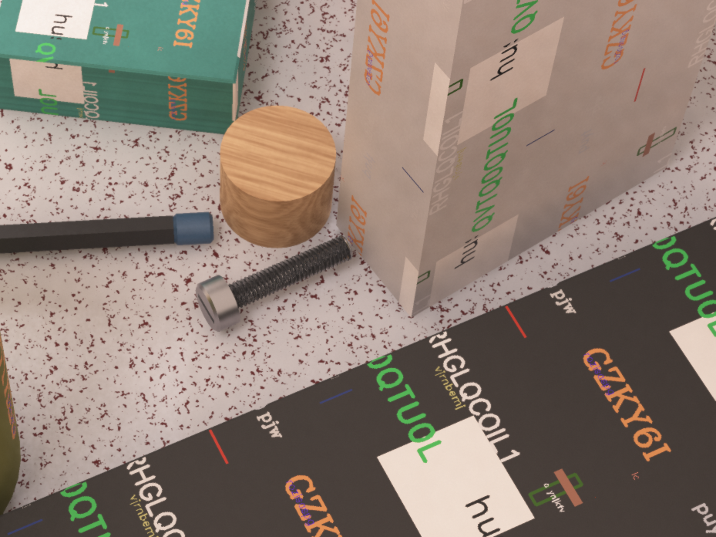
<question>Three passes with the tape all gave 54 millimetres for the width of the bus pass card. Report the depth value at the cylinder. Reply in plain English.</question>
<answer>The camera sees the cylinder at a depth of 595 millimetres.</answer>
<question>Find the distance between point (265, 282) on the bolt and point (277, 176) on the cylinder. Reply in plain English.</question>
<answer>The vector from point (265, 282) on the bolt to point (277, 176) on the cylinder has a length of 31 millimetres.</answer>
